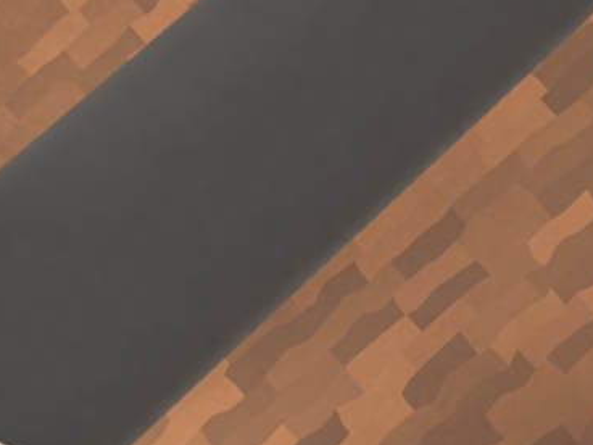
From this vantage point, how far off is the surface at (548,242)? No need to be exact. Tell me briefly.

About 35 inches.

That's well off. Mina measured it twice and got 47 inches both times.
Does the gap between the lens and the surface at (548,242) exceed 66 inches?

No.

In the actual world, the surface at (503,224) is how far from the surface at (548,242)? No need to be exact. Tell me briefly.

1 inch

